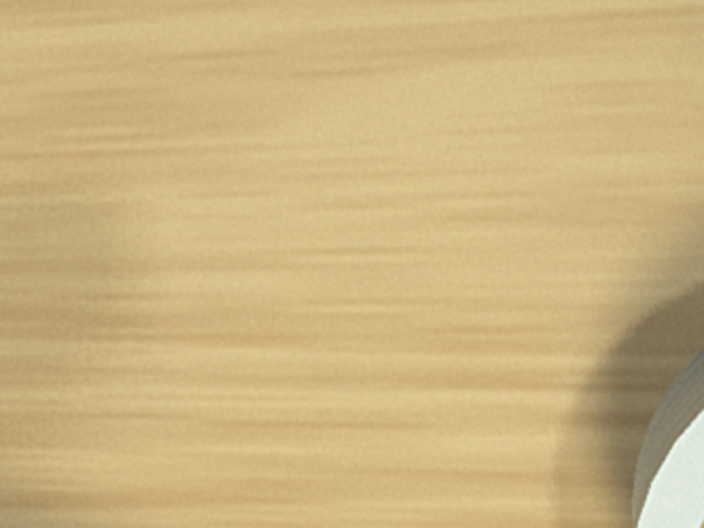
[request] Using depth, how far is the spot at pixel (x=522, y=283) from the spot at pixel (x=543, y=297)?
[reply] 0.5 centimeters.
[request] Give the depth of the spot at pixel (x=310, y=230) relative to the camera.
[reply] 21.7 centimeters.
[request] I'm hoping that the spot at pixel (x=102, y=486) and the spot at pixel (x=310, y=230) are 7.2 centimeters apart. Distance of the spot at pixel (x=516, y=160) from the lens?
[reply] 20.4 centimeters.
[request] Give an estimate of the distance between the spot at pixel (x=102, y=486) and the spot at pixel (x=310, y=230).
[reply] 7.6 centimeters.
